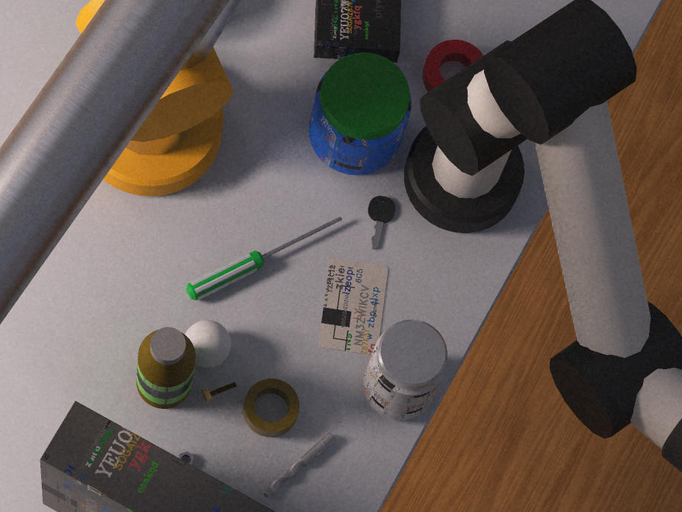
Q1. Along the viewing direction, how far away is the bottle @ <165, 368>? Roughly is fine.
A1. The distance between the lens and the bottle @ <165, 368> is 7 feet.

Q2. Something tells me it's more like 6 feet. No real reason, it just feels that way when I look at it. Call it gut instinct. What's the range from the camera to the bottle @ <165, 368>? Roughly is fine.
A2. The distance between the lens and the bottle @ <165, 368> is 7 feet.

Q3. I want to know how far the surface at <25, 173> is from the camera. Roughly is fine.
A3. The camera is separated from the surface at <25, 173> by 6 feet.

